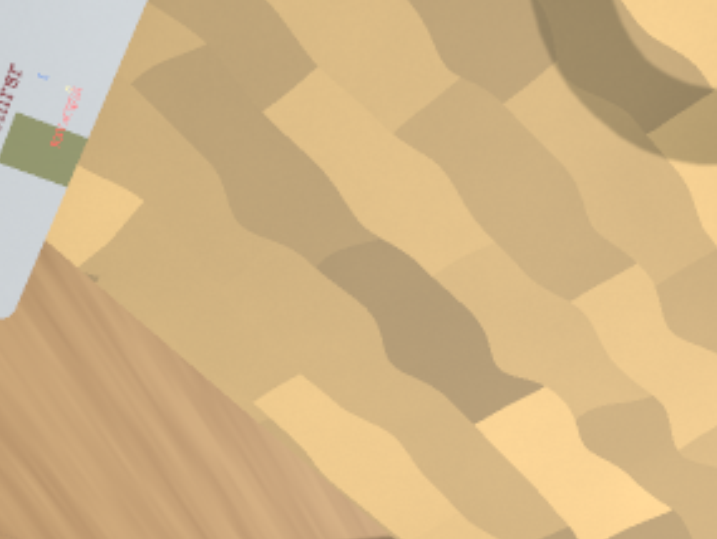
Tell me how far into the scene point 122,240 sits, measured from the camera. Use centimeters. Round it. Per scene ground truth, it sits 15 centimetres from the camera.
15 centimetres
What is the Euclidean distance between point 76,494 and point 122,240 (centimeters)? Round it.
around 5 centimetres
